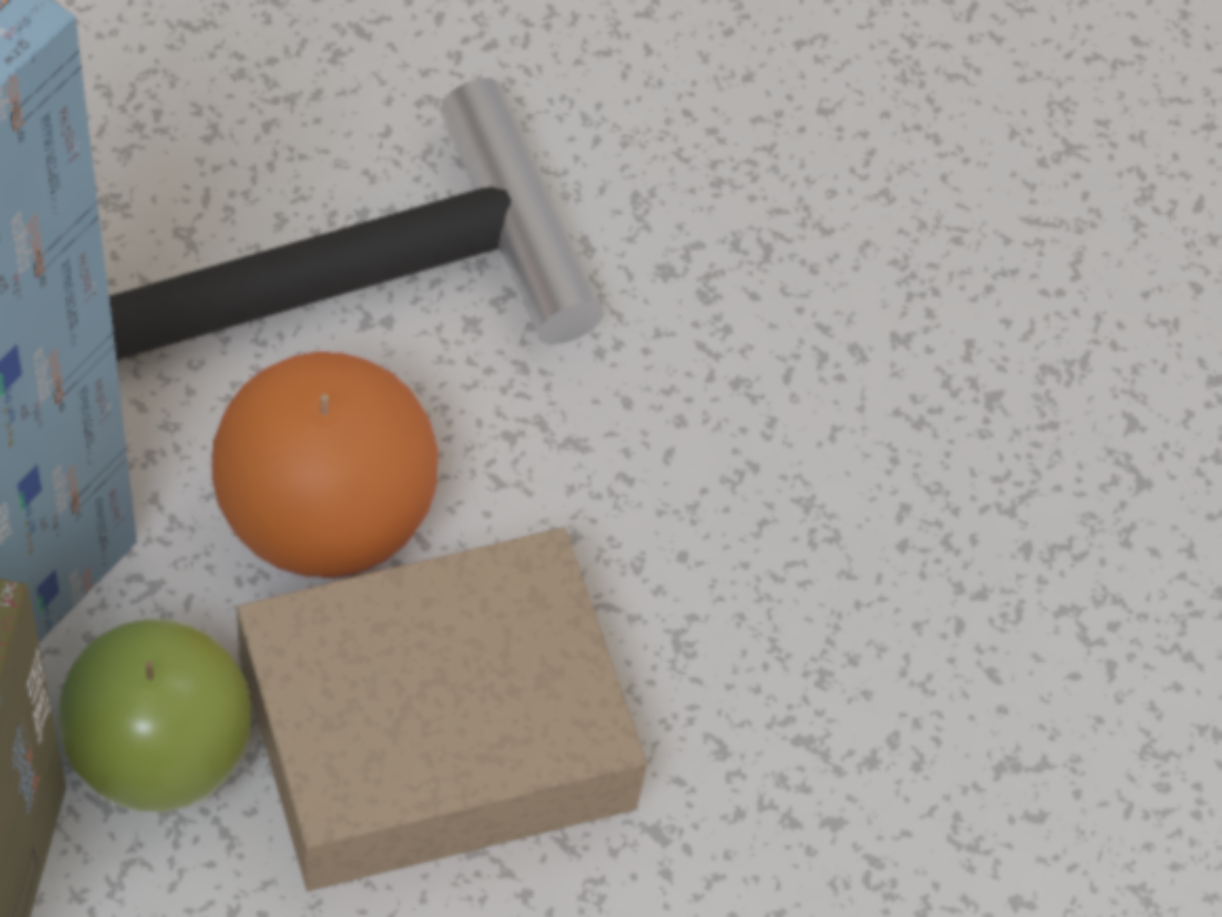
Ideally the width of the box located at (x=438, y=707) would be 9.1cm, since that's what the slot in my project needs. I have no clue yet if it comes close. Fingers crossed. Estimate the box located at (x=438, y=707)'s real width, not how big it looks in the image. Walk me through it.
Distance from the camera ≈ 106.0 cm
Edges: (265, 750), (610, 664)
Size in pixels = sqrt((610 - 265)^2 + (750 - 664)^2) = 356 px
Focal length ≈ 3060 px
Real size = distance from the camera * size in pixels / focal length = 106.0 * 356 / 3060 = 12.3 cm
